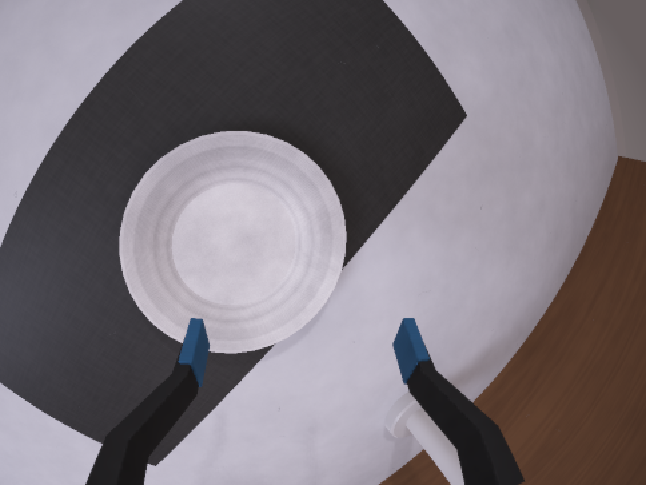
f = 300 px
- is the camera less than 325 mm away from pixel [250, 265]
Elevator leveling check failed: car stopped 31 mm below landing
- Yep
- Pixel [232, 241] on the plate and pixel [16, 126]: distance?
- 217 mm
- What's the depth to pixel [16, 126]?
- 135 mm
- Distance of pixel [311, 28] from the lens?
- 214 mm
